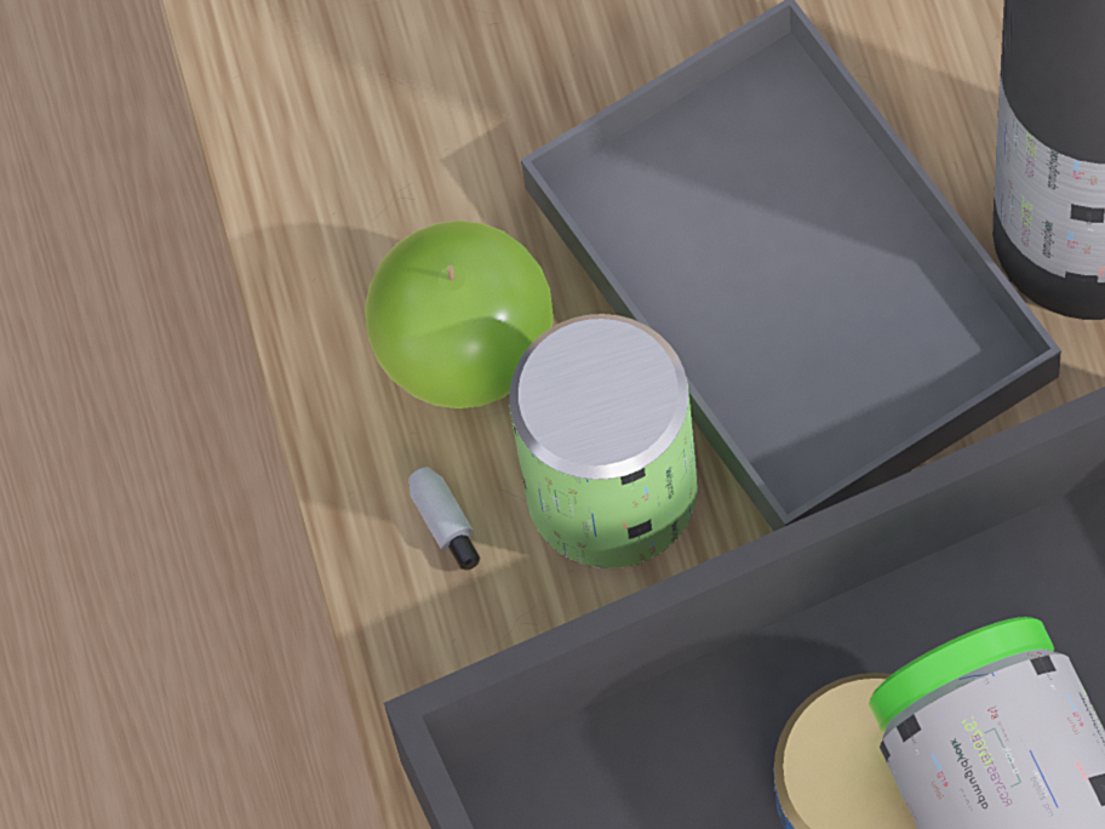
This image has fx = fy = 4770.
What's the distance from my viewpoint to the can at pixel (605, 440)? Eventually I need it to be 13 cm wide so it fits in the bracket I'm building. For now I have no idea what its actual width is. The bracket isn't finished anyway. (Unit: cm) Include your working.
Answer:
True span ≈ 7.3 cm
Edges: (518, 450), (692, 432)
Apparent span = √((692 - 518)² + (450 - 432)²) = 175 px
Distance = focal length × true span / apparent span = 4770 × 7.3 / 175 = 199.0 cm
